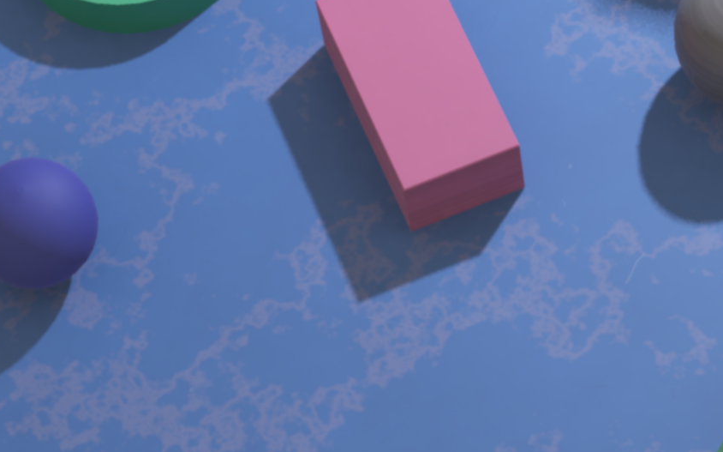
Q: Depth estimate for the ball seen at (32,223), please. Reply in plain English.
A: The camera depth at the ball seen at (32,223) is 5.3 ft.
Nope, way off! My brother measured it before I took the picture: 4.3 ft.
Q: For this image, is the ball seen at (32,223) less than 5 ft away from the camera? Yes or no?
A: yes
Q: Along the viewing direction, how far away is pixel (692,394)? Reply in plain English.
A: The z-distance from the camera to pixel (692,394) is 4.3 ft.
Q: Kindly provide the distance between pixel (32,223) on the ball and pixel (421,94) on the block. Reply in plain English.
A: The distance from pixel (32,223) on the ball to pixel (421,94) on the block is 0.5 ft.
